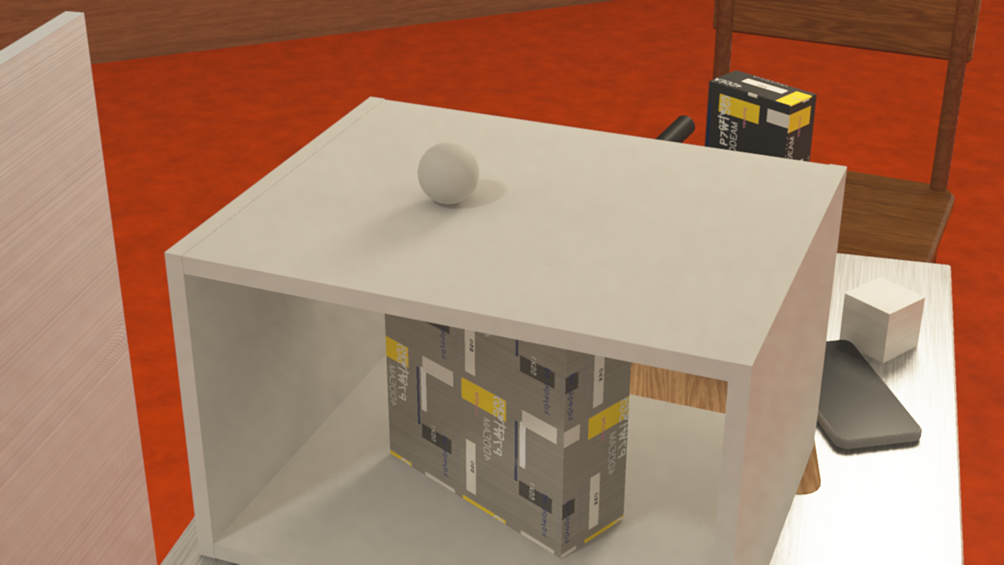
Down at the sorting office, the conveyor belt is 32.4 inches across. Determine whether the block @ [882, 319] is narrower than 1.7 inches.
no

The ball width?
Close to 1.5 inches.

